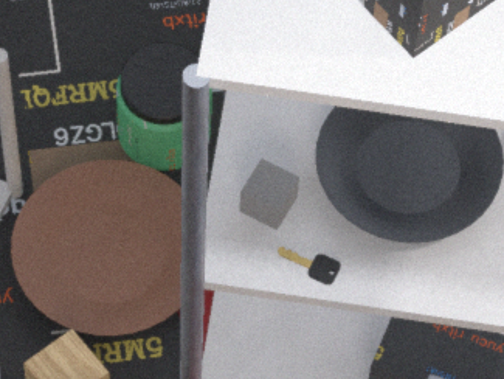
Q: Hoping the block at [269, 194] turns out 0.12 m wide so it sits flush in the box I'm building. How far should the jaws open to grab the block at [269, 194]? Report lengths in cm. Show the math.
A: Depth ≈ 202.0 cm
Endpoints: (247, 183), (290, 204)
Size in the image = sqrt((290 - 247)^2 + (204 - 183)^2) = 48 px
Focal length ≈ 2560 px
Real size = depth * size in the image / focal length = 202.0 * 48 / 2560 = 3.8 cm
